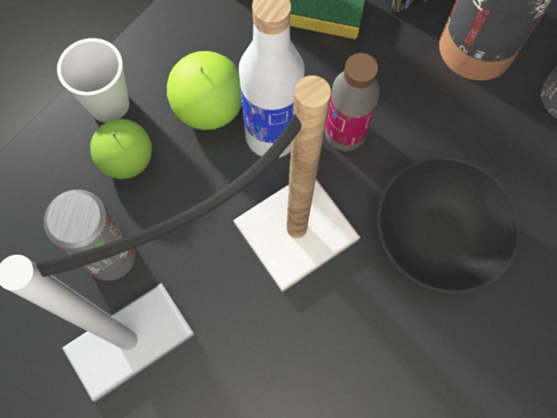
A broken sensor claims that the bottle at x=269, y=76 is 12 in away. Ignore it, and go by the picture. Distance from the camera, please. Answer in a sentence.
The z-distance from the camera to the bottle at x=269, y=76 is 22.2 in.

